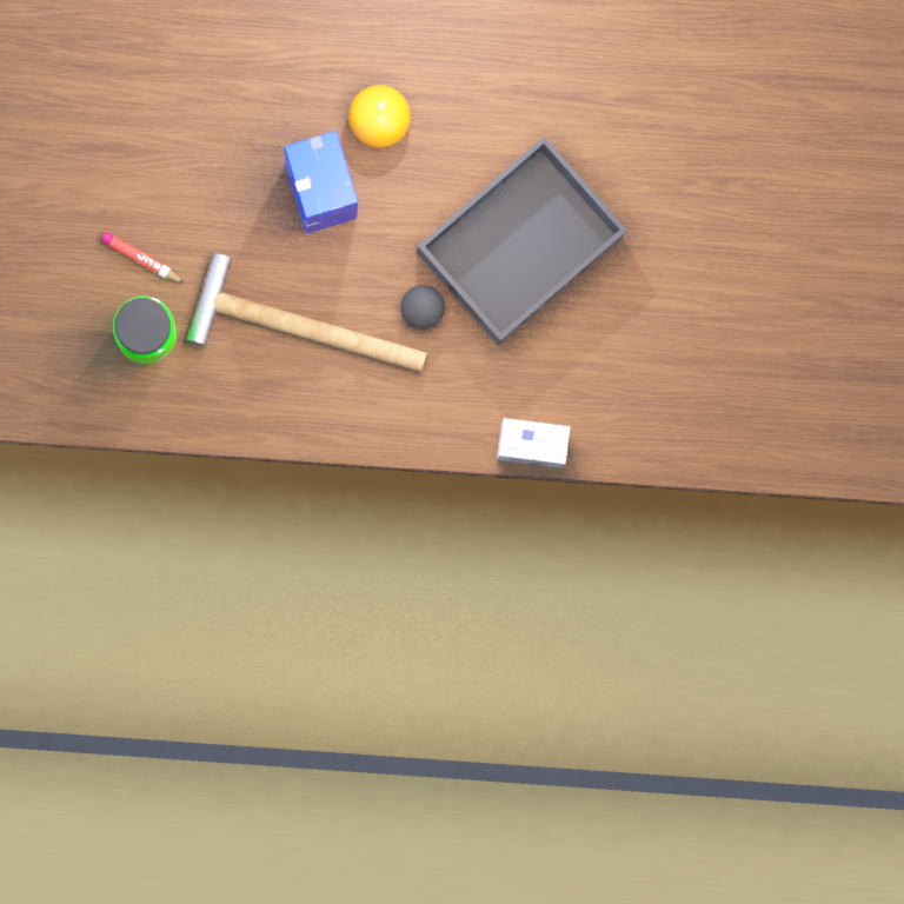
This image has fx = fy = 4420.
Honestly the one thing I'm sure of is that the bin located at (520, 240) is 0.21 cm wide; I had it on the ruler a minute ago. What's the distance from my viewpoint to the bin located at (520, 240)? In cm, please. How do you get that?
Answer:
0.21 cm can't be right, so I'll go by the picture.
Physical size ≈ 21.2 cm
Endpoints: (456, 297), (586, 184)
Size in the image = sqrt((586 - 456)^2 + (297 - 184)^2) = 172 px
Distance = focal length * physical size / size in the image = 4420 * 21.2 / 172 = 544.8 cm
